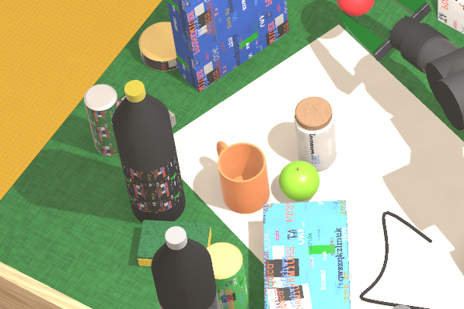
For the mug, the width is 0.07 metres.
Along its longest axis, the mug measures 0.11 metres.
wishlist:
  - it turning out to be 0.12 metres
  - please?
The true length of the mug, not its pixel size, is 0.11 metres.
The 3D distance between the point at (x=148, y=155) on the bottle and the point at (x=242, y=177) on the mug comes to 0.25 metres.
